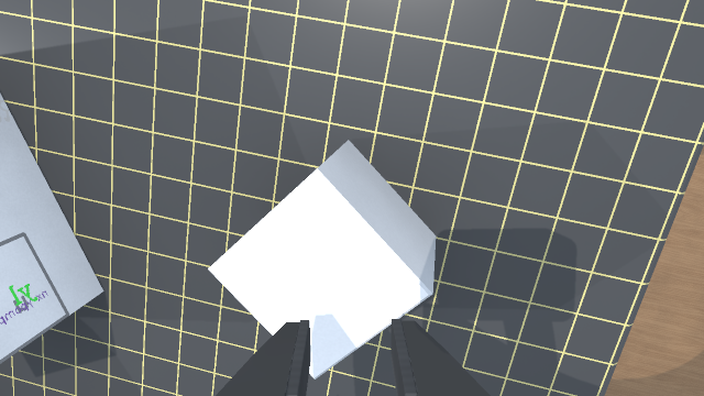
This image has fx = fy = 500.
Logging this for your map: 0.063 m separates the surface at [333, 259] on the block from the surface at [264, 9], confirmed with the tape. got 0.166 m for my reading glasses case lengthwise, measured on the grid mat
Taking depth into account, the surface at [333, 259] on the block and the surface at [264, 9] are 0.063 m apart.
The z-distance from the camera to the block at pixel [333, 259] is 0.097 m.
